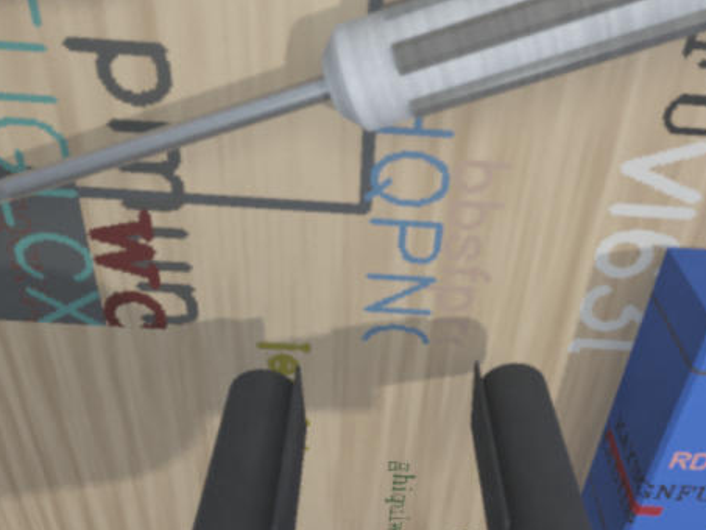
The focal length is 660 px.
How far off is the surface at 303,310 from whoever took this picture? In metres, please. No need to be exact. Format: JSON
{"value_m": 0.13}
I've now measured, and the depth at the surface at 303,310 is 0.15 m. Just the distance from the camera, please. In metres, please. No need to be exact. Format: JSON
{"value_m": 0.15}
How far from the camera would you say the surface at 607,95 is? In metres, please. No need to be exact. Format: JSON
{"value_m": 0.12}
